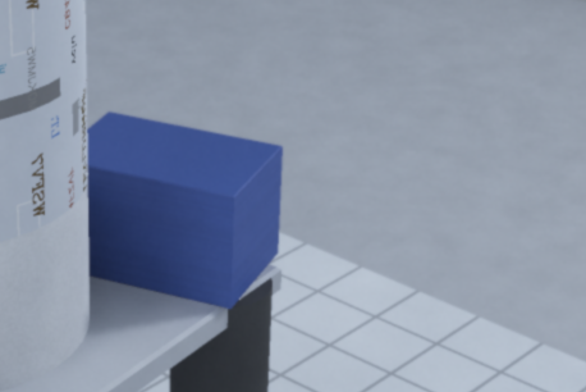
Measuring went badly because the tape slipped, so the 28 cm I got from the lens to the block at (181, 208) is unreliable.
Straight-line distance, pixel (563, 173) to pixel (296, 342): 200.2 cm.
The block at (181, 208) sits 44.2 cm from the camera.
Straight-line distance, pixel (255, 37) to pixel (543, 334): 109.6 cm.
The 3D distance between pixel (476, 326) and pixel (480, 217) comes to 180 cm.
